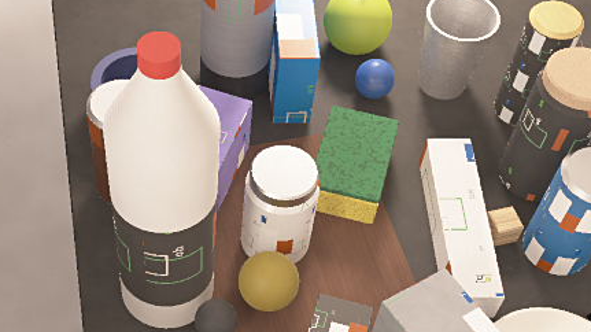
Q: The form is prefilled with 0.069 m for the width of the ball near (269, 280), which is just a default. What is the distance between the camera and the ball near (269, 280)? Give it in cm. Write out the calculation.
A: Physical span ≈ 5.4 cm
Opposite edges: (239, 281), (298, 281)
Span in pixels = 298 − 239 = 59 px
Focal length ≈ 930 px
Distance = focal length × physical span / span in pixels = 930 × 5.4 / 59 = 85.1 cm
